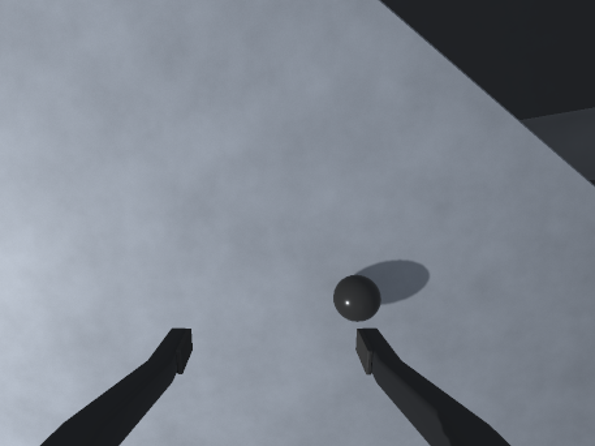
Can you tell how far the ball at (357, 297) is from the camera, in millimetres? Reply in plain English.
Seen from the camera, the ball at (357, 297) lies at a depth of 284 mm.
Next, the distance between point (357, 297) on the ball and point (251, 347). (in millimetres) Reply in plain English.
Taking depth into account, point (357, 297) on the ball and point (251, 347) are 115 mm apart.
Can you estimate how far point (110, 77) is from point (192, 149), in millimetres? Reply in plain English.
Going straight from point (192, 149) to point (110, 77) covers 83 mm.
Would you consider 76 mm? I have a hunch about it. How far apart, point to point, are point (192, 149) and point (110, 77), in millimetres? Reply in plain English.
From point (192, 149) to point (110, 77) it is 83 mm.
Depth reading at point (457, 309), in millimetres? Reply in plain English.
The z-distance from the camera to point (457, 309) is 335 mm.
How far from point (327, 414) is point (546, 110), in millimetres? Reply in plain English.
The distance from point (546, 110) to point (327, 414) is 1276 mm.
